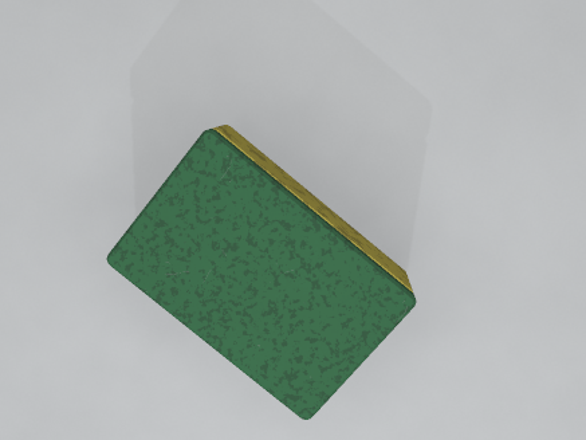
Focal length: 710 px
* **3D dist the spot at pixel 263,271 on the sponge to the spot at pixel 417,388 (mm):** 86
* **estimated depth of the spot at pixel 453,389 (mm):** 275
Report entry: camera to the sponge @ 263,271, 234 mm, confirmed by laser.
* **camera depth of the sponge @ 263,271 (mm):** 234
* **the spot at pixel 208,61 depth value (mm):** 259
